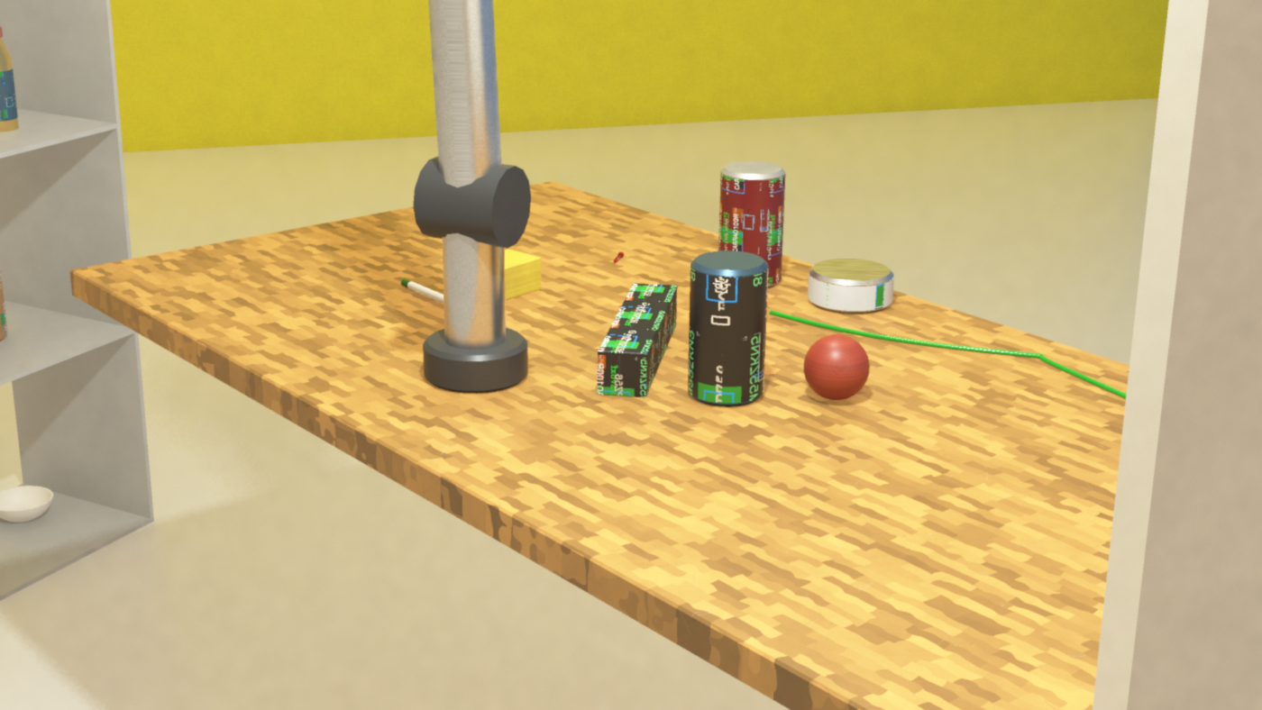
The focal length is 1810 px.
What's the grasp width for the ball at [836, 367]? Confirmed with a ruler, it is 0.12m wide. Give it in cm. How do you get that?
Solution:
Actual size = 12.0 cm (as stated)
There's nothing to calculate: the width is 12.0 cm.
